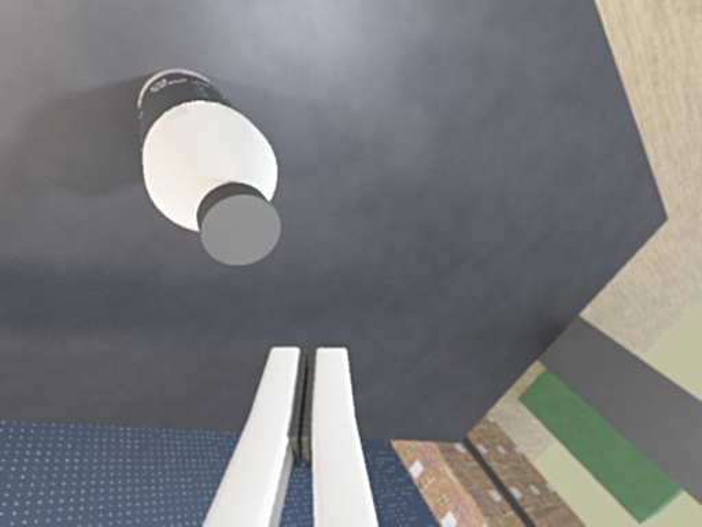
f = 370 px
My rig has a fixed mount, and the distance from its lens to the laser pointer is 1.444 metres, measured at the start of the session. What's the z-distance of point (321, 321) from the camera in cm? about 47.8 centimeters
